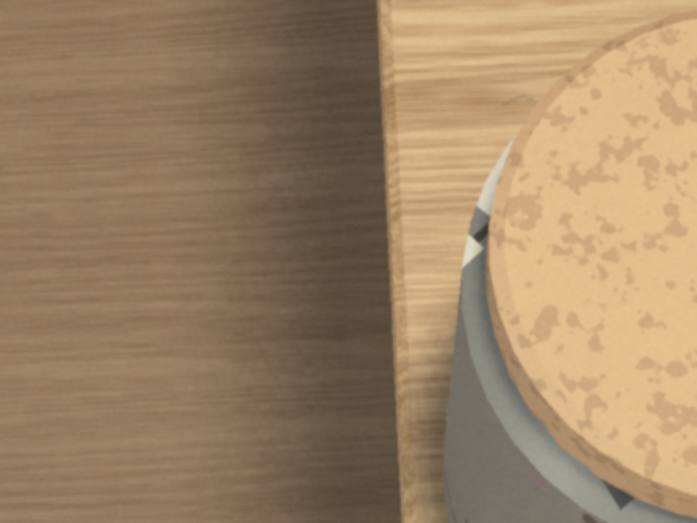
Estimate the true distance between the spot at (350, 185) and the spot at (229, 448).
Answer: Just about 12.4 centimeters.
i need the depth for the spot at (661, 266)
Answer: 38.4 centimeters from the camera.
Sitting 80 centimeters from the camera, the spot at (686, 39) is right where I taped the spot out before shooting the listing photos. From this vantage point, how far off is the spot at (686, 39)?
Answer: Based on your figure, 80 centimeters.
